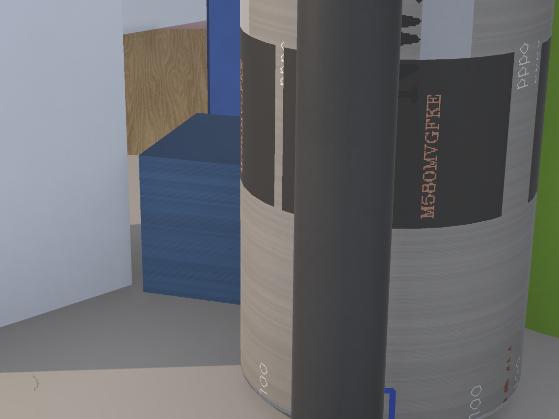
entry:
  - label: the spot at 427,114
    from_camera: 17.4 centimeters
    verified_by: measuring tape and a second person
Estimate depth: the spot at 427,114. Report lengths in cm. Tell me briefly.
That's 17.4 centimeters.

